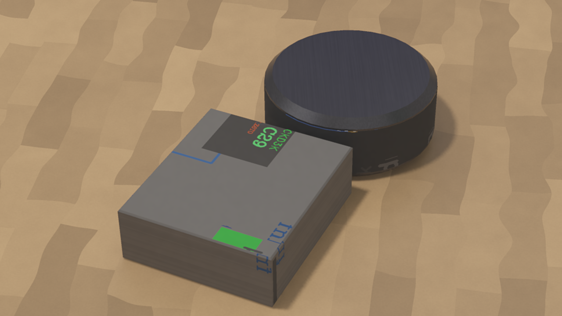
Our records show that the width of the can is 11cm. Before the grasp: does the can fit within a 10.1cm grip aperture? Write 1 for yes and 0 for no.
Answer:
0
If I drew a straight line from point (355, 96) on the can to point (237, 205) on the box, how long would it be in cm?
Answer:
Around 11.5cm
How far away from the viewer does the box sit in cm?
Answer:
Around 69.6cm
